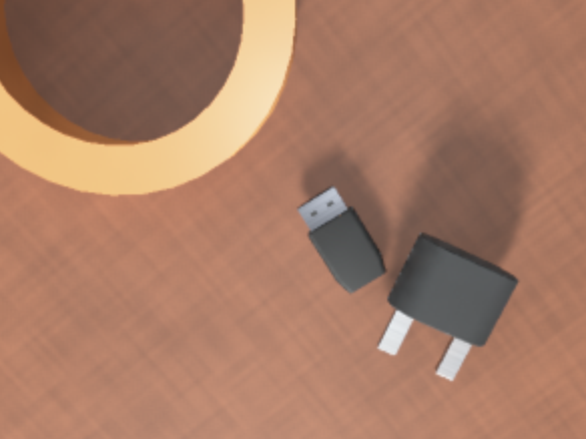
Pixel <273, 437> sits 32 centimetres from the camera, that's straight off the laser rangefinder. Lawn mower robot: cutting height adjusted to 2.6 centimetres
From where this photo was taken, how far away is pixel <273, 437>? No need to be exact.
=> The depth is 32 centimetres.
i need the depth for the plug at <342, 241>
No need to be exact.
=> That's 30 centimetres.
